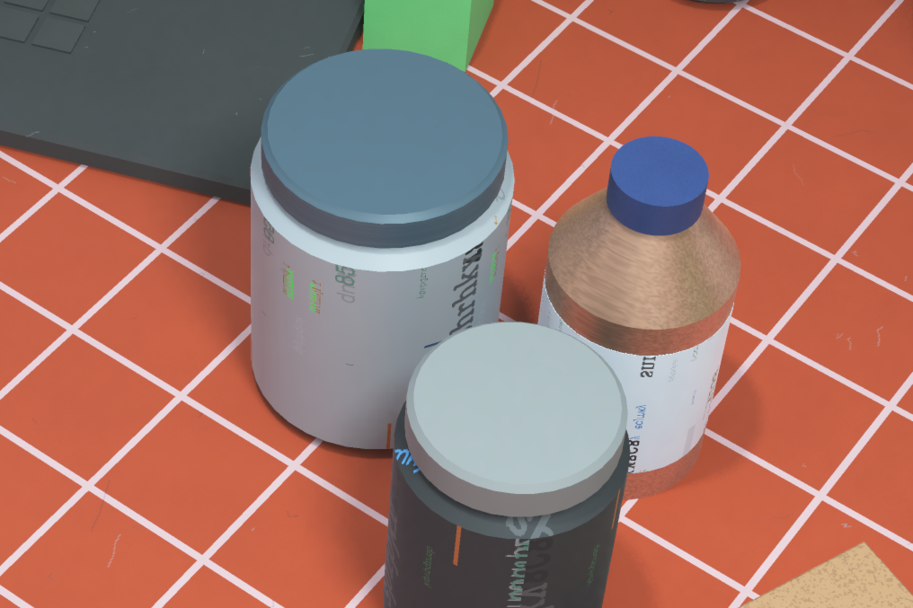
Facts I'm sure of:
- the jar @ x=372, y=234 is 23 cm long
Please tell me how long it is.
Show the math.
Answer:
True span ≈ 23.0 cm (given)
No estimate is needed, so the answer is 23.0 cm.
